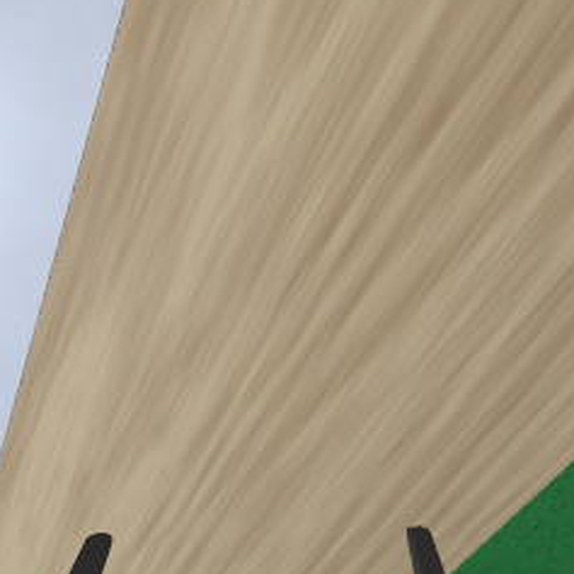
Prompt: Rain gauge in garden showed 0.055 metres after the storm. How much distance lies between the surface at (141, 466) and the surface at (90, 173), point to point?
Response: Roughly 0.152 metres.

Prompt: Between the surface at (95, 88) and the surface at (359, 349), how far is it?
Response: Roughly 0.148 metres.

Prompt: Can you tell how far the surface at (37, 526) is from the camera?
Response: Roughly 0.322 metres.

